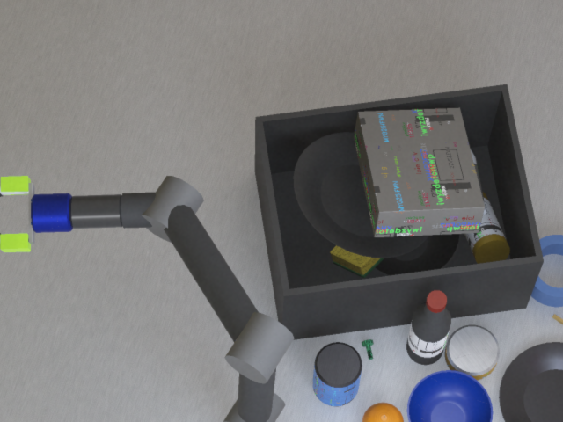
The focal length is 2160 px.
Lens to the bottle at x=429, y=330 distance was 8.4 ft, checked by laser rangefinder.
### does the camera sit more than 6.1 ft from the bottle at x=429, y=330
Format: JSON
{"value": true}

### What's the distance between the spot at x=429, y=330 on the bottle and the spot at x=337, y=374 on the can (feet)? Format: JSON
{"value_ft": 0.4}

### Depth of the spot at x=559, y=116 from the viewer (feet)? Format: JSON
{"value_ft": 9.2}

